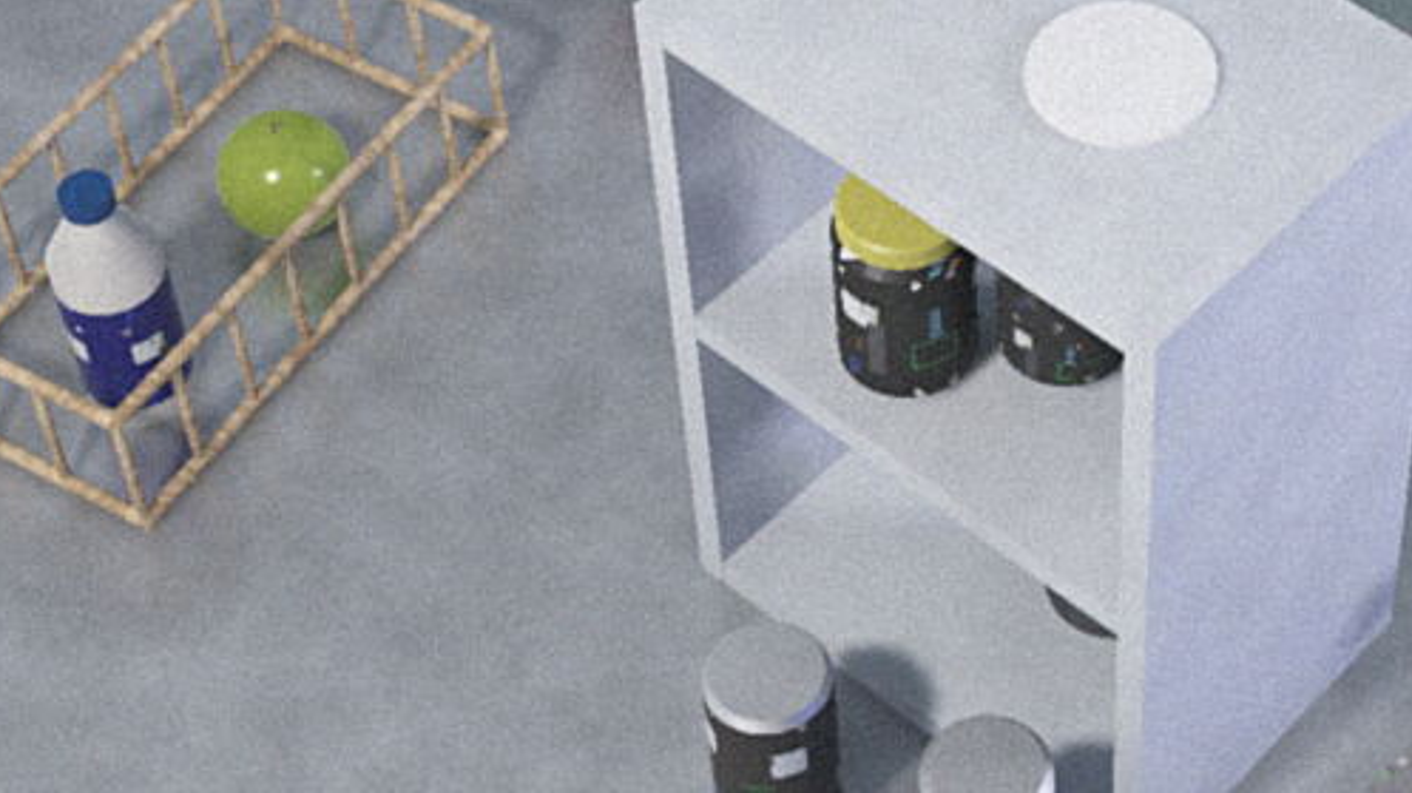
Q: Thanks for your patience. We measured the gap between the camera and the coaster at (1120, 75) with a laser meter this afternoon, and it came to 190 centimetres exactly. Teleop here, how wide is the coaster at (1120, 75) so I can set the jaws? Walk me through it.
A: Distance = 190.0 cm (your figure)
Edges: (1027, 73), (1214, 73)
Span in the image = 1214 − 1027 = 187 px
Focal length ≈ 3570 px
Physical span = distance × span in the image / focal length = 190.0 × 187 / 3570 = 10.0 cm
